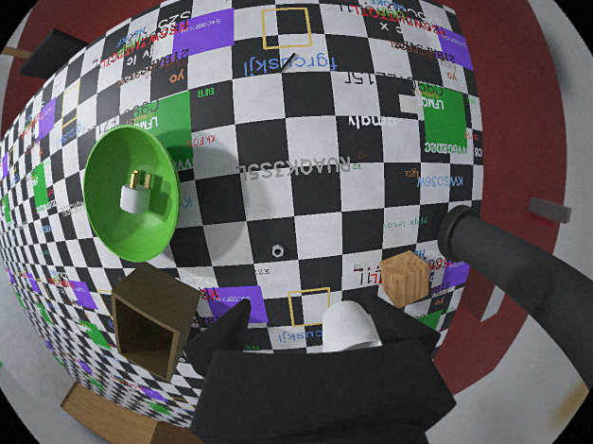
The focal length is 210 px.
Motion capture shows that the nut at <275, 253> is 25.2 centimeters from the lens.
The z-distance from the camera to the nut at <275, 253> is 25.2 centimeters.
